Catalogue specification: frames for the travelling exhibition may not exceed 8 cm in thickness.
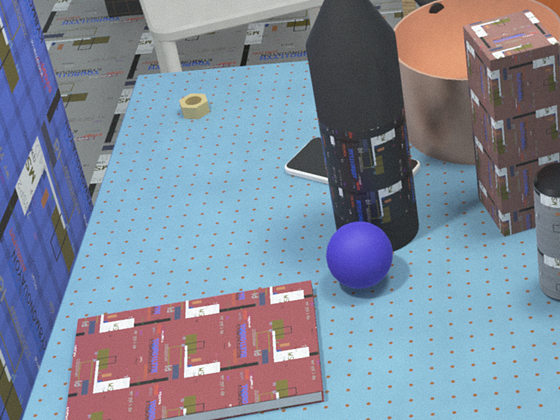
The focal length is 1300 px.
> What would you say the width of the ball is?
Just about 6 cm.
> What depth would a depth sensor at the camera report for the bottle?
The bottle sits about 126 cm away.
